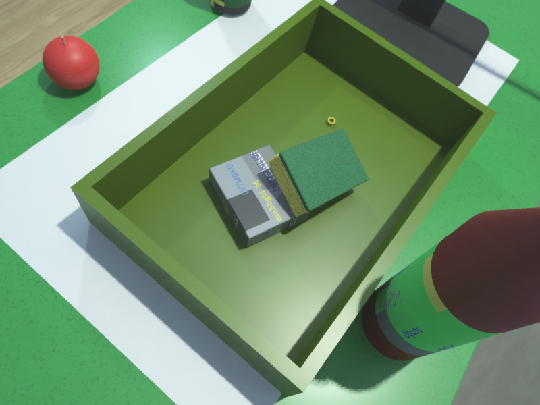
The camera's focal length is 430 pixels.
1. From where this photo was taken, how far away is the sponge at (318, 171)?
0.437 meters
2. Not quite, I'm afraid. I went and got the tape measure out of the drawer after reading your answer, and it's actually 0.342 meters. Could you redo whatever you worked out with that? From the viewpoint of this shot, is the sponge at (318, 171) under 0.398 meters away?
yes
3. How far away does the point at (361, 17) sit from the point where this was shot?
0.494 meters
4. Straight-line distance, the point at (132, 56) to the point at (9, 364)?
0.295 meters
